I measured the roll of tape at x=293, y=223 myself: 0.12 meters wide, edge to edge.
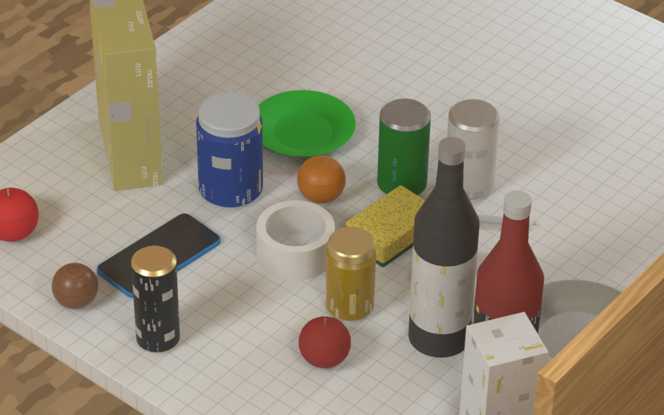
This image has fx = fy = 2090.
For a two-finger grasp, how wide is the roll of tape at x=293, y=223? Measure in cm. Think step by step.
Real span = 12.0 cm (given)
No estimate is needed, so the answer is 12.0 cm.
